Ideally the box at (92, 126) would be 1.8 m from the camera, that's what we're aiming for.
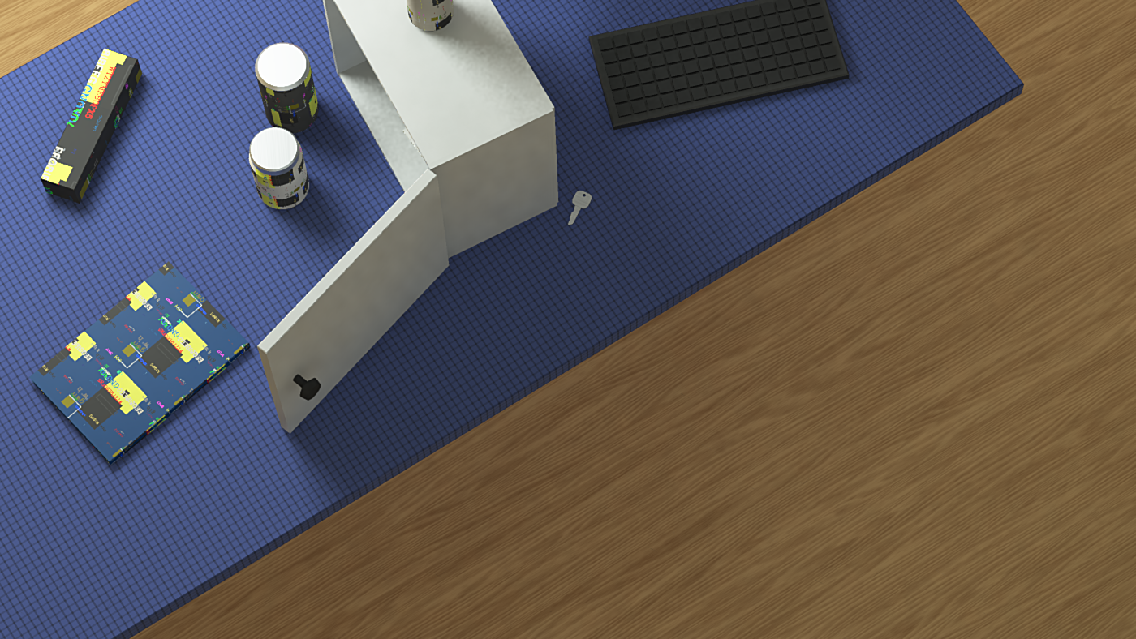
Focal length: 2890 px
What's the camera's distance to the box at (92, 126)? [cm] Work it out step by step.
Actual size: about 19.9 cm
Edges: (57, 195), (126, 55)
Size in the image = sqrt((126 - 57)^2 + (195 - 55)^2) = 156 px
Depth = focal length * actual size / size in the image = 2890 * 19.9 / 156 = 368.7 cm
